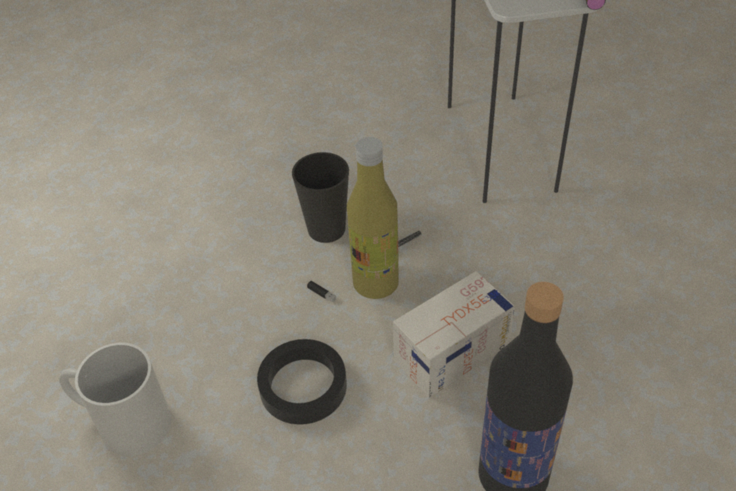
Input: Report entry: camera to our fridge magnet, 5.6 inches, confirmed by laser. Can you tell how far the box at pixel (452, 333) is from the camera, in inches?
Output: approx. 37.8 inches
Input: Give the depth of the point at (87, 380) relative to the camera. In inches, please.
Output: approx. 36.7 inches
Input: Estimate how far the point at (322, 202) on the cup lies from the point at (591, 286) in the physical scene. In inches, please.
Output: approx. 14.2 inches
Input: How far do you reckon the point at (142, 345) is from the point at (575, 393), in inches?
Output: approx. 20.7 inches
